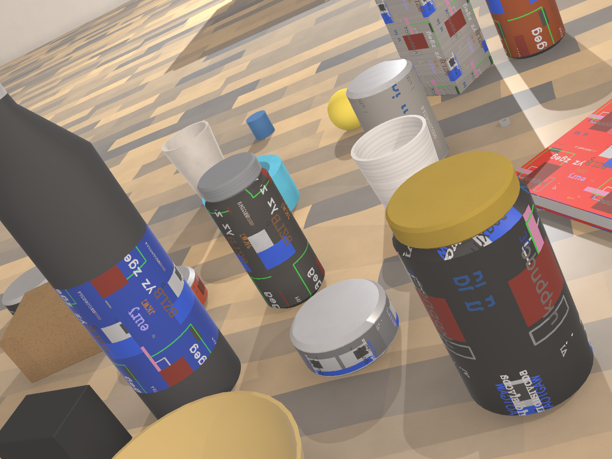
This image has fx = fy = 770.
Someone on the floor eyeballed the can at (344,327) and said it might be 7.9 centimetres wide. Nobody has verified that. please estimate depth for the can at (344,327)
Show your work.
Actual span ~ 8.2 cm
Edges: (300, 354), (389, 301)
Span in the image = sqrt((389 - 300)**2 + (354 - 301)**2) = 104 px
Depth = focal length * actual span / span in the image = 770 * 8.2 / 104 = 60.7 cm
